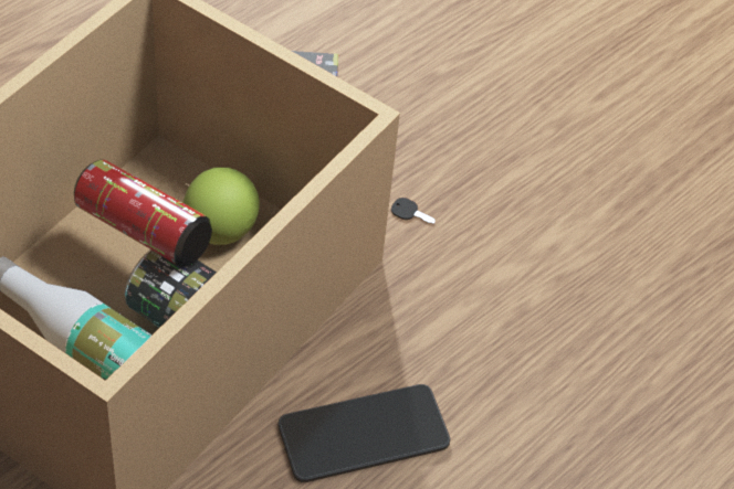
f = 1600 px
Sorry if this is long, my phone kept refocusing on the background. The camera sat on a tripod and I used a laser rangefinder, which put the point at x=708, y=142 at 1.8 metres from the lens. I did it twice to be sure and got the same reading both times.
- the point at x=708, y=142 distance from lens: 1.8 metres.
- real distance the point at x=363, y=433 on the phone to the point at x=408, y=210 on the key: 0.29 metres.
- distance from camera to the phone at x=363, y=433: 1.52 metres.
